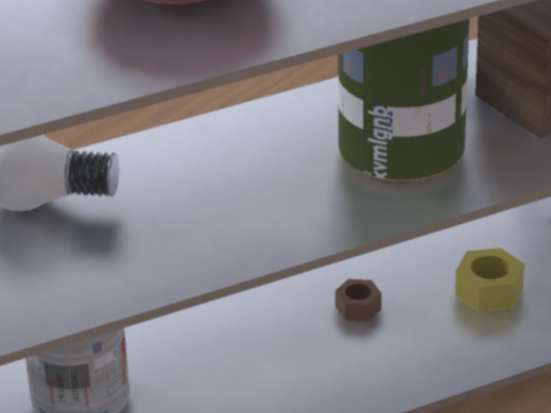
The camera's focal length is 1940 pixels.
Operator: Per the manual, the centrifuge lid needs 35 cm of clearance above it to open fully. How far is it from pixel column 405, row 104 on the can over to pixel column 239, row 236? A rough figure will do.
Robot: Estimated: 12 cm.
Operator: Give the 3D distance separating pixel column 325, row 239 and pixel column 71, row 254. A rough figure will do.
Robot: Roughly 14 cm in a straight line.
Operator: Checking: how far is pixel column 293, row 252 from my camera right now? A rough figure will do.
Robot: That's 107 cm.
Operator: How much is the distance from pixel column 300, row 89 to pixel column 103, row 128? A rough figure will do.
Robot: 27 cm
